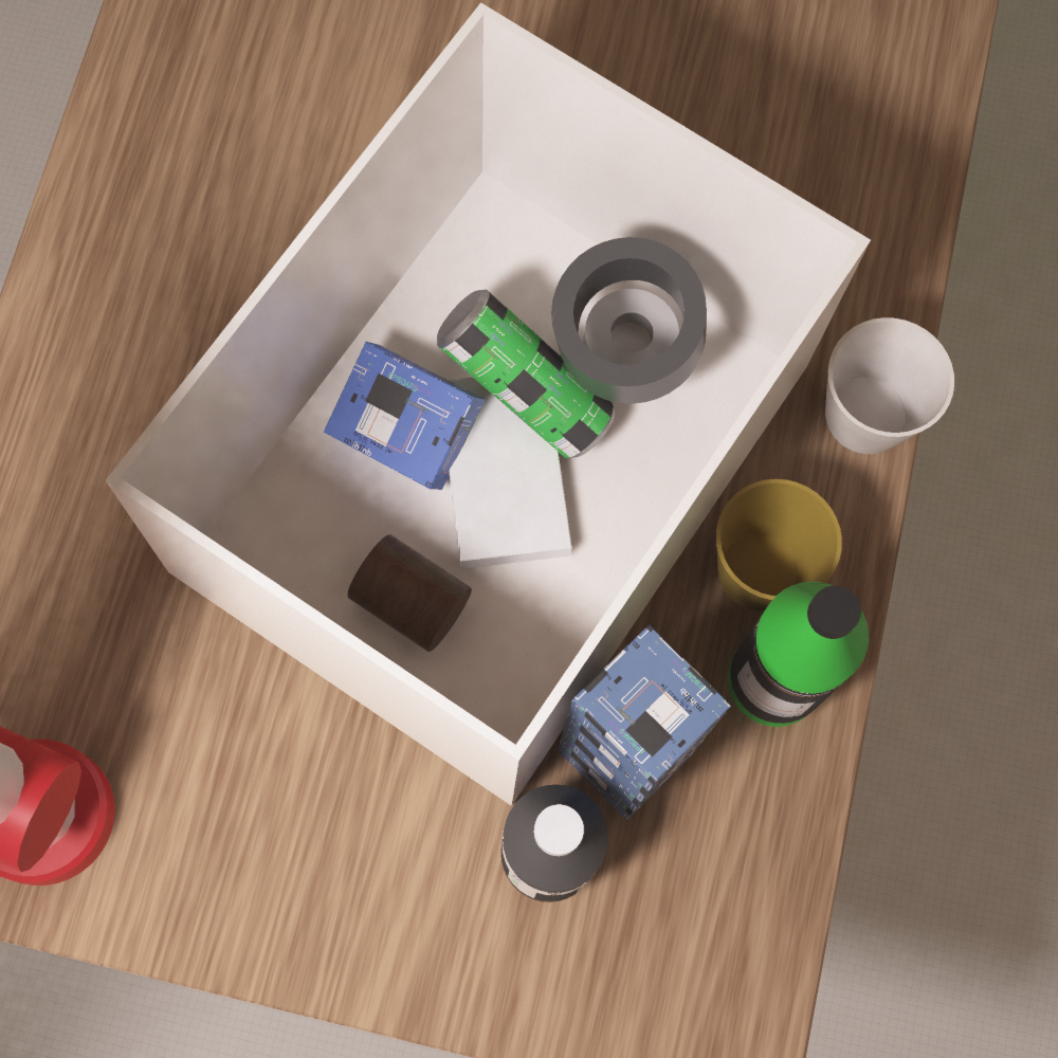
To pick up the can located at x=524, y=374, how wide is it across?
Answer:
0.05 m
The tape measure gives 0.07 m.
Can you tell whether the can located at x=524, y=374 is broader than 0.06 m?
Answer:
yep
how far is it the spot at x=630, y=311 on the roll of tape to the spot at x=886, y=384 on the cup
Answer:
0.27 m
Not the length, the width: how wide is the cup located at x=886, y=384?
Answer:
0.13 m
